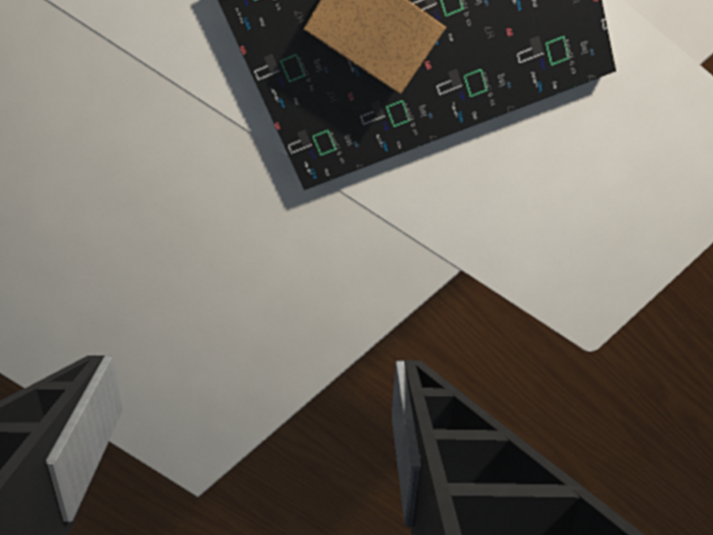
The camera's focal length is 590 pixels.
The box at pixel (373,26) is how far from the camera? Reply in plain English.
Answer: About 0.355 metres from the camera.
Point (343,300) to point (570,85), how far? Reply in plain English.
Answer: ~0.242 metres
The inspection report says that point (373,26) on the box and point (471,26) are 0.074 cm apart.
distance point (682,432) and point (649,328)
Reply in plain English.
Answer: Looks like 0.382 metres.
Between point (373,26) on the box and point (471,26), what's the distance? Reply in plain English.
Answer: 0.074 cm can't be right. It looks like about 0.074 metres.
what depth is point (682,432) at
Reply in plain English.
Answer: 1.711 metres, roughly.
